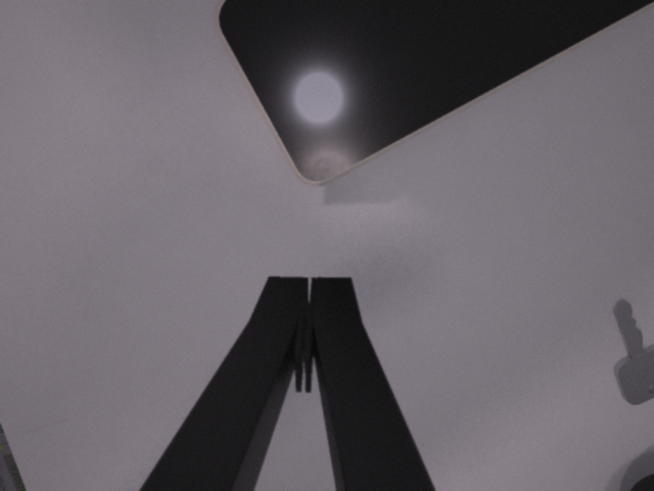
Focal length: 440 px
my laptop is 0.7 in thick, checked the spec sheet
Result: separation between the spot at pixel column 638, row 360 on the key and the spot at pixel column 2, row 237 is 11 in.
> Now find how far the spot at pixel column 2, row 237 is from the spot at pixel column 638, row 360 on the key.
The segment joining the spot at pixel column 638, row 360 on the key and the spot at pixel column 2, row 237 has a length of 11 in.
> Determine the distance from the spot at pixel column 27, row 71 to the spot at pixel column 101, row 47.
Going straight from the spot at pixel column 27, row 71 to the spot at pixel column 101, row 47 covers 1.1 in.
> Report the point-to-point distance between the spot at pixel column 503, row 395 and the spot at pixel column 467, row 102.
Taking depth into account, the spot at pixel column 503, row 395 and the spot at pixel column 467, row 102 are 5.4 in apart.
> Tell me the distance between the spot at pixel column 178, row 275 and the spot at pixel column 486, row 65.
The straight-line distance between the spot at pixel column 178, row 275 and the spot at pixel column 486, row 65 is 5.6 in.
